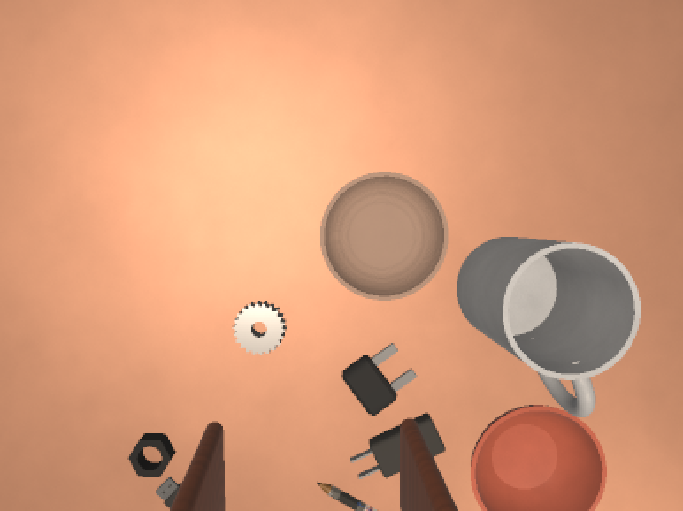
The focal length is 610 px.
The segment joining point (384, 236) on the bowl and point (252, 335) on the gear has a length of 11.3cm.
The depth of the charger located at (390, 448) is 41.4cm.
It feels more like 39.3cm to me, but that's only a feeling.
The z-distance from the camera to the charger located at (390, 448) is 41.4cm.
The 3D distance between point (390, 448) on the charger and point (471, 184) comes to 18.9cm.
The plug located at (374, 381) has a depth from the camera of 41.2cm.
